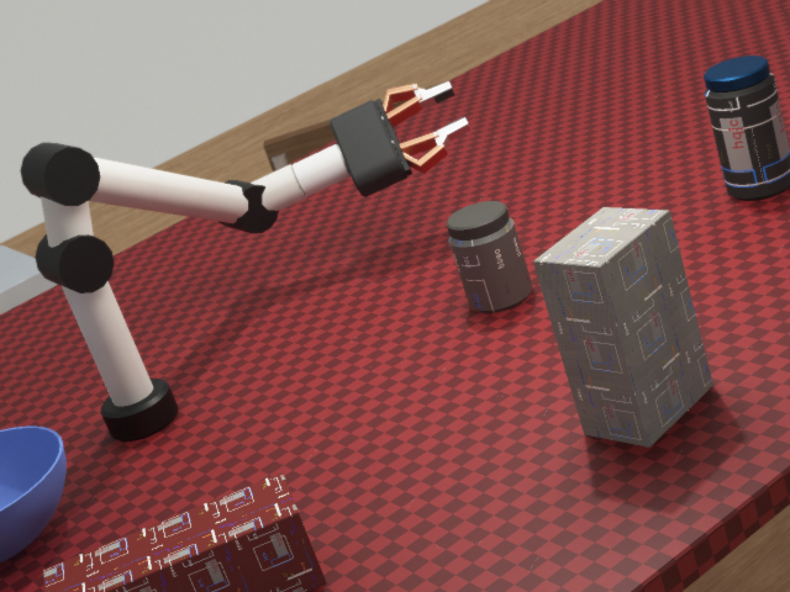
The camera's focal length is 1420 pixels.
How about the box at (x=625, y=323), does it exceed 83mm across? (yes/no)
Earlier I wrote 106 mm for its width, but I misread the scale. Yes
